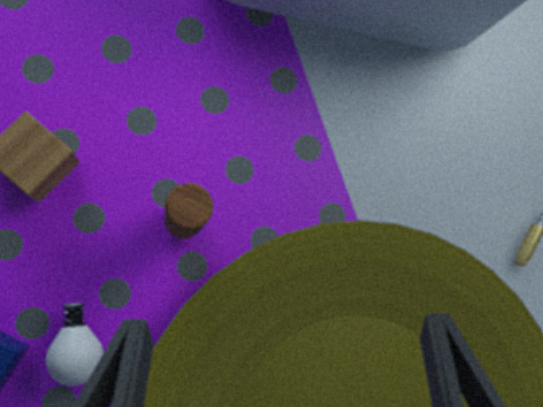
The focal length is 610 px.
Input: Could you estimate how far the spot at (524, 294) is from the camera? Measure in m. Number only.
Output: 0.383
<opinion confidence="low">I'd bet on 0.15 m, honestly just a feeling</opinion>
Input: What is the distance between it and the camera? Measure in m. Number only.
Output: 0.383
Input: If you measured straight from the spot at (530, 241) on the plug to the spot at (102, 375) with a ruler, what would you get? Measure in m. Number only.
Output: 0.324
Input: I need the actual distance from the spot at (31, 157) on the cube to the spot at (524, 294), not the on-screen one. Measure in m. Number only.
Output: 0.303
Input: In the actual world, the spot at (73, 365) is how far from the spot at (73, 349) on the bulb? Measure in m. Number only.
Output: 0.008
